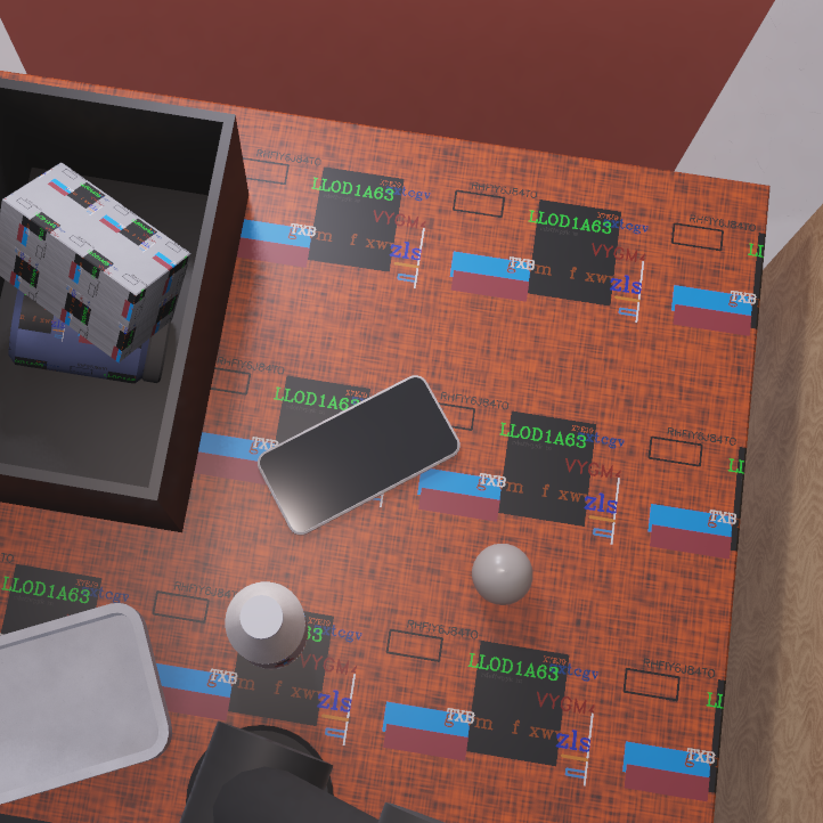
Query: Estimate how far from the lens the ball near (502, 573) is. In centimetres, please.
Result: 113.7
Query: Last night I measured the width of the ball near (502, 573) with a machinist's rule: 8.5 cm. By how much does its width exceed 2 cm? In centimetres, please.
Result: 6.5
